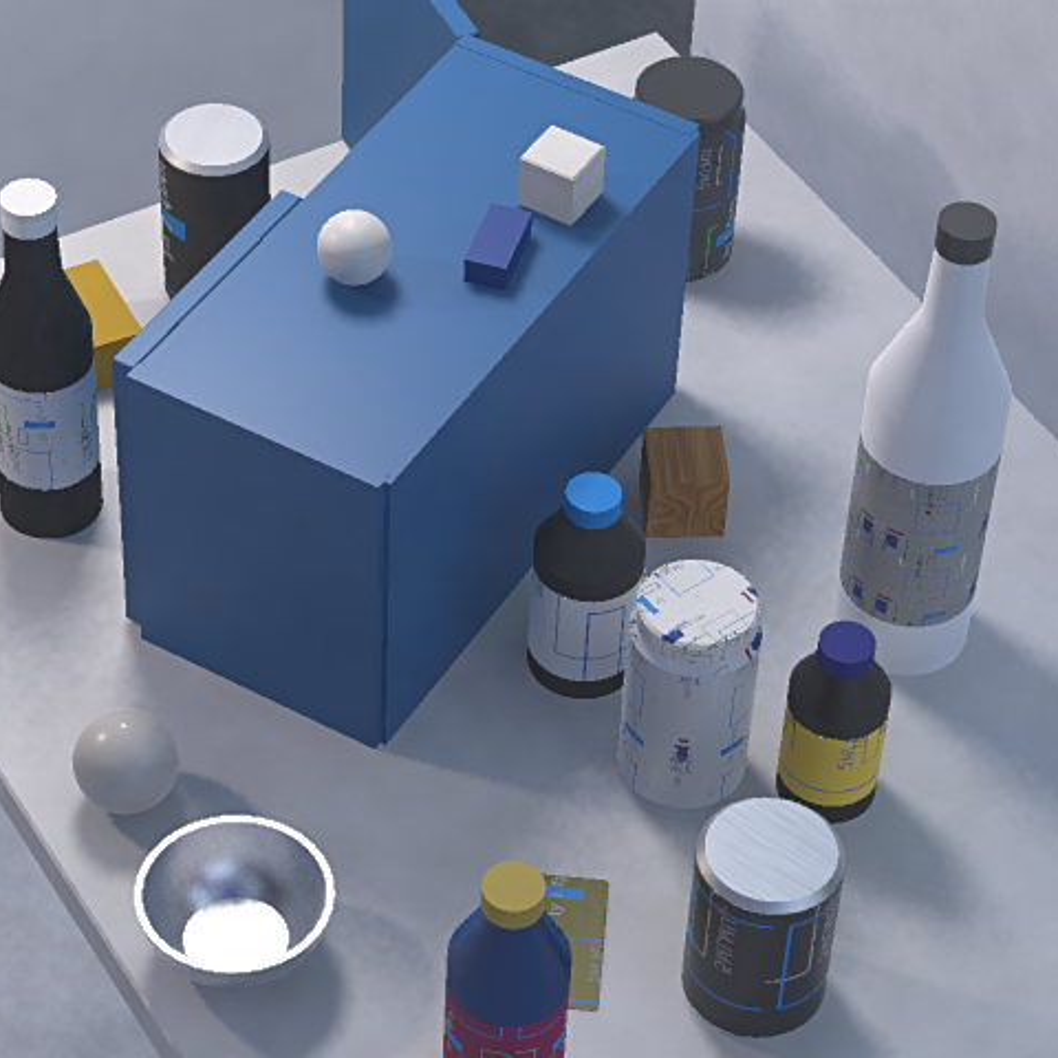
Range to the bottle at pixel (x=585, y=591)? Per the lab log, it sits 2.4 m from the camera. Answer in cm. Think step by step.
Depth = 240.0 cm (your figure)
So the depth is 240.0 cm.
